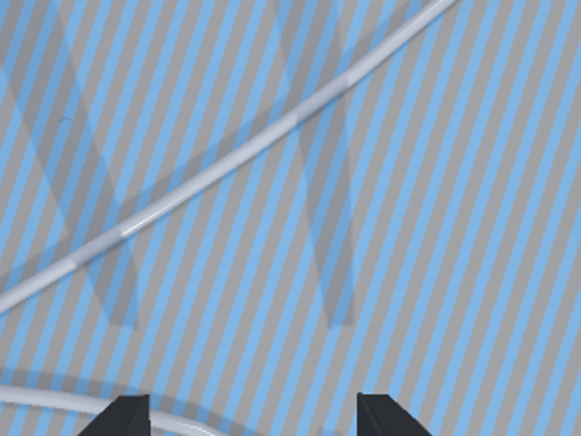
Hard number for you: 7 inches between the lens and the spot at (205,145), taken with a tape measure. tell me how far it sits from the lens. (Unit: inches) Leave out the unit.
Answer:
7
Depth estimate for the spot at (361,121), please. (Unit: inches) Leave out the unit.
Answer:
7
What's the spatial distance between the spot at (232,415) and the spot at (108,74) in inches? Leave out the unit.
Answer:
5
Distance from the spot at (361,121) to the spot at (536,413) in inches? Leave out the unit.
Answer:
5
